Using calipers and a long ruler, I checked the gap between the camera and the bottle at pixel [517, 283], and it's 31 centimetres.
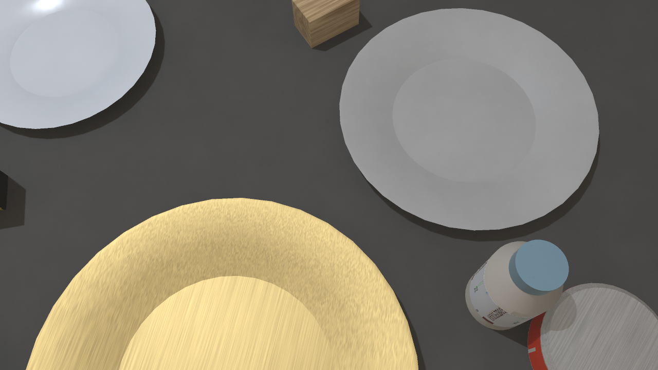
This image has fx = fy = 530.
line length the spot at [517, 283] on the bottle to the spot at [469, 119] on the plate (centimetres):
18
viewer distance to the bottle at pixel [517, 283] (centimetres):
31
